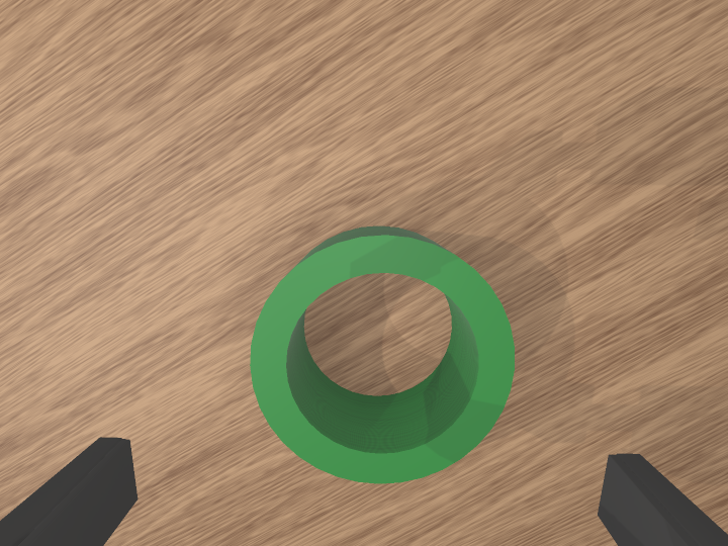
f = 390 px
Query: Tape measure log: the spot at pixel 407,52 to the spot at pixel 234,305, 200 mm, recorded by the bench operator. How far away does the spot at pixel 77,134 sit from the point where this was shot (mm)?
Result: 251 mm
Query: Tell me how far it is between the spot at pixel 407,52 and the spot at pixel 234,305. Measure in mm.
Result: 200 mm
